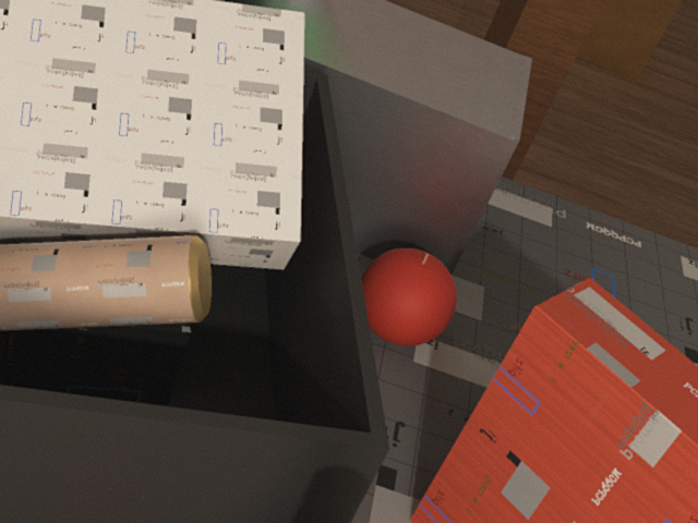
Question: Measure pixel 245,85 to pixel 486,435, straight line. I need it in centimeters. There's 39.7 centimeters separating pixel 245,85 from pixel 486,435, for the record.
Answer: 39.7 centimeters

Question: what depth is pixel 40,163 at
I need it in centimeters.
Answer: 92.6 centimeters

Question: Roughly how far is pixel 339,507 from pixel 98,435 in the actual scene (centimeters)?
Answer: 20 centimeters

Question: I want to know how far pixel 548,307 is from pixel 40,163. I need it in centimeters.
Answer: 45.8 centimeters

